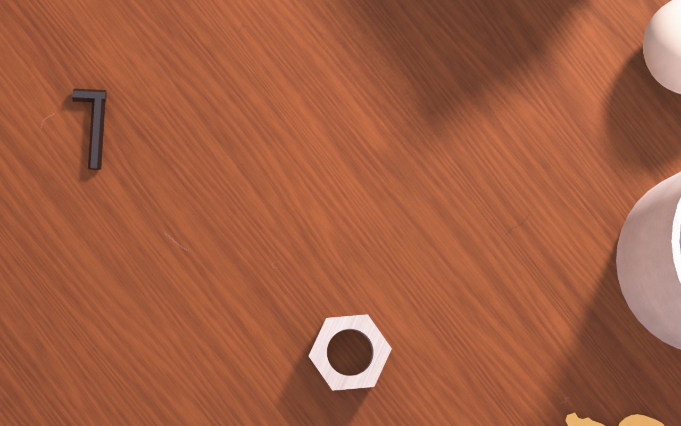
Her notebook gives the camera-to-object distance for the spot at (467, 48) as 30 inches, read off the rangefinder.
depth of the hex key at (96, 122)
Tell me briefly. 29.4 inches from the camera.
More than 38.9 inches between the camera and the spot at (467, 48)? nope
